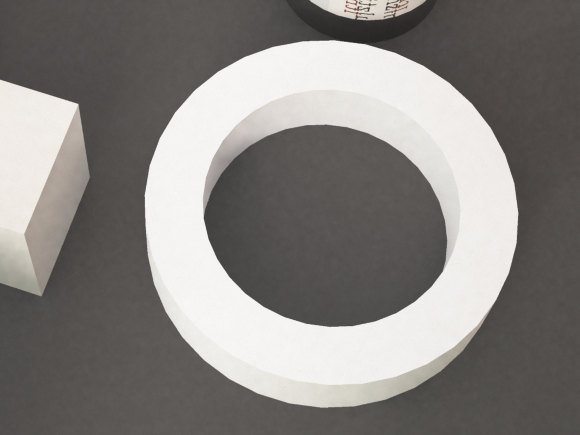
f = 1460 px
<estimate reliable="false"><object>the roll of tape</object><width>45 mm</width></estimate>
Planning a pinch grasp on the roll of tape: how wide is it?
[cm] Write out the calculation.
Depth ≈ 42.6 cm
Edge pixels: (146, 230), (517, 217)
Apparent size = √((517 − 146)² + (230 − 217)²) = 371 px
Physical size = depth × apparent size ÷ focal length = 42.6 × 371 ÷ 1460 = 10.8 cm
